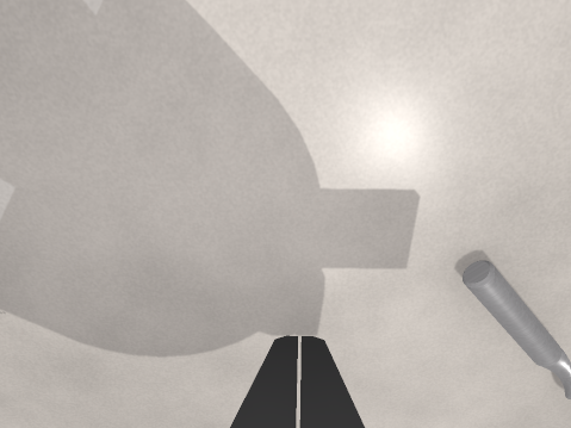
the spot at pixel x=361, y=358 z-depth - 4 in
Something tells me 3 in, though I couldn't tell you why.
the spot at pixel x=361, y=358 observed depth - 4 in
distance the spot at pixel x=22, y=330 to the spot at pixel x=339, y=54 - 4 in
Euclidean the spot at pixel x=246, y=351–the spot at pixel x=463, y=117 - 3 in
